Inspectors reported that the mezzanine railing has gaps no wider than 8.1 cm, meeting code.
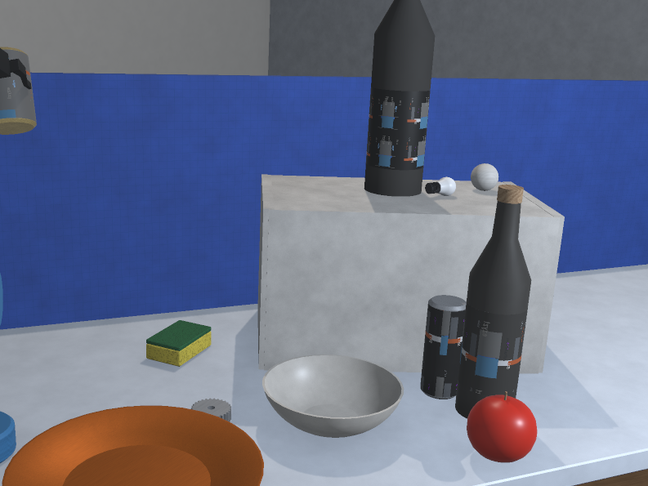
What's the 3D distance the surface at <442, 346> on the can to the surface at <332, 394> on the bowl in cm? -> 15.8 cm
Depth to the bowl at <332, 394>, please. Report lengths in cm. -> 104.4 cm
